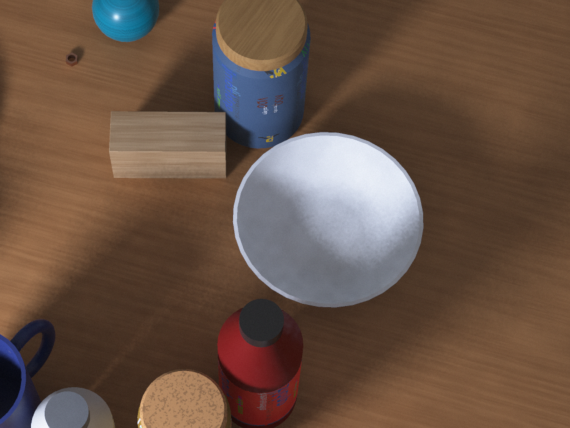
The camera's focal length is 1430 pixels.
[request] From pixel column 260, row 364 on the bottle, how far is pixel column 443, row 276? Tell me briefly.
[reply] 23.6 cm or so.
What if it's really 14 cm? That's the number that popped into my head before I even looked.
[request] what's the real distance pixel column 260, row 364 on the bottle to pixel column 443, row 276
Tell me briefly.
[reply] About 23.6 cm apart.
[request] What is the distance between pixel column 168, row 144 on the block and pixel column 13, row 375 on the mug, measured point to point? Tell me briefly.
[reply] About 21.7 cm, straight-line.
